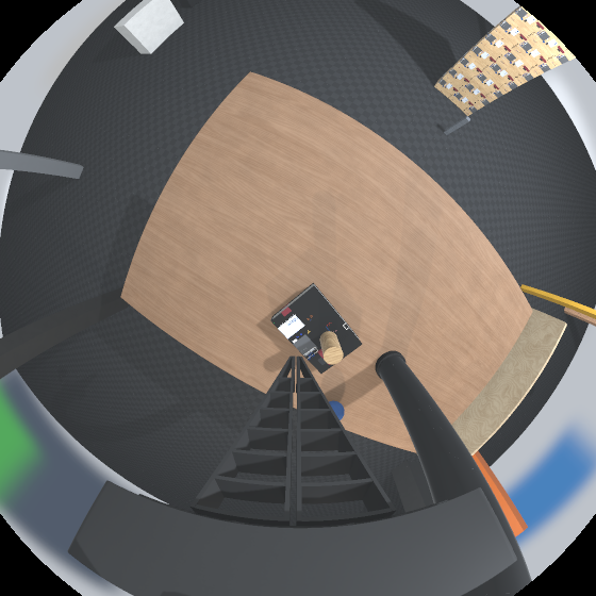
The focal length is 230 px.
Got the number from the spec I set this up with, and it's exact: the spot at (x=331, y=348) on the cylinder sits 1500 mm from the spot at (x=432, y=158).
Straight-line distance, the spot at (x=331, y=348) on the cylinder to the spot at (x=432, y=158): 1500 mm.
